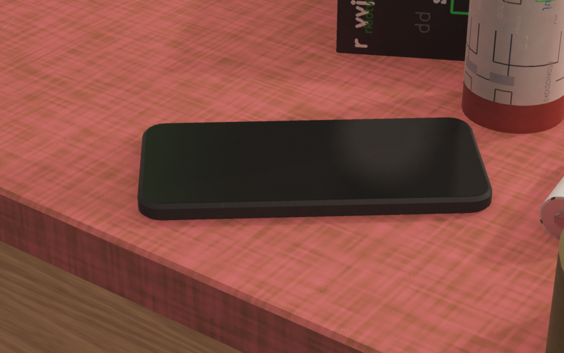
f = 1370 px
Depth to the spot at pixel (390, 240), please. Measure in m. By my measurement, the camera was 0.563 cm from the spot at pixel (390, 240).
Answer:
Roughly 0.563 meters. The 0.563 cm figure must have the wrong number or unit.
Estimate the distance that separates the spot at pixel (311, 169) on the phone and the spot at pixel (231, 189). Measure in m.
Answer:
Approximately 0.038 meters
